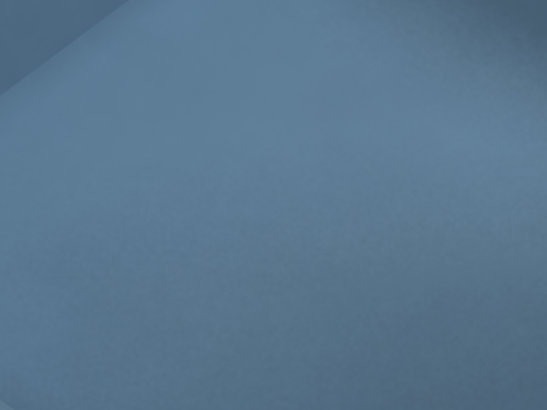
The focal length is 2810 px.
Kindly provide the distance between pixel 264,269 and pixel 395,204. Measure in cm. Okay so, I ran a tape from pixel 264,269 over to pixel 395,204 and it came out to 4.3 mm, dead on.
About 4.3 cm, going by the photo. Is 4.3 mm a typo?
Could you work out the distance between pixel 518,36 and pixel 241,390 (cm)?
15.5 cm
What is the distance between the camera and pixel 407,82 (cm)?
81 cm
